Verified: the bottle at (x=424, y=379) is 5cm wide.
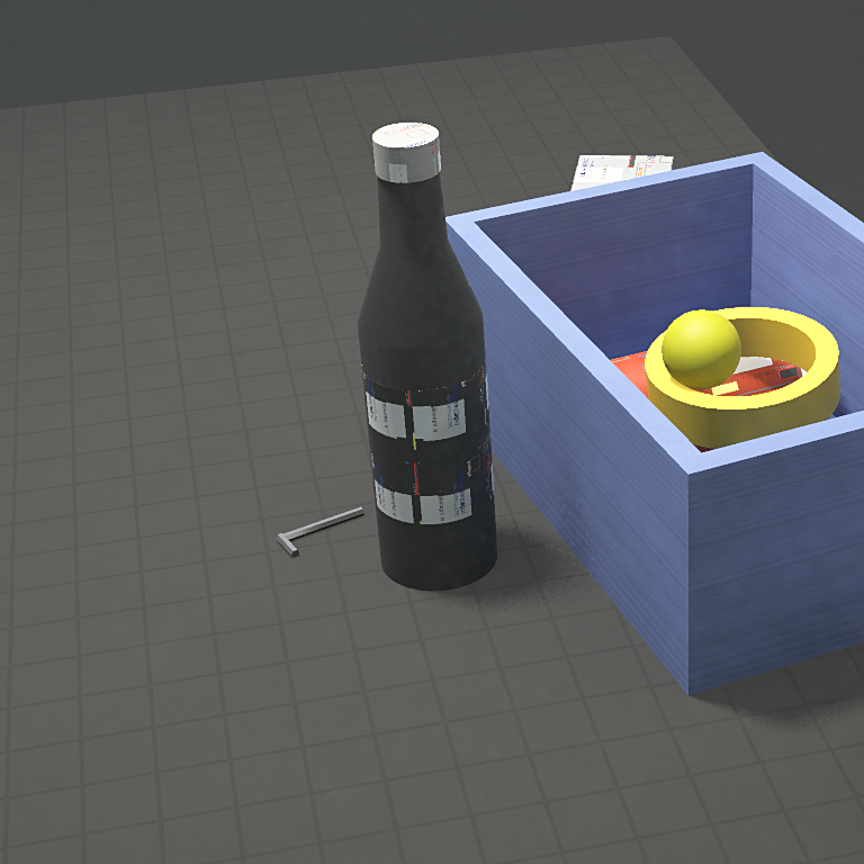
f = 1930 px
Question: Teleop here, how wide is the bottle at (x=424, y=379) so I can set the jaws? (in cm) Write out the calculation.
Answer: Actual span = 5.0 cm (given)
No estimate is needed, so the answer is 5.0 cm.
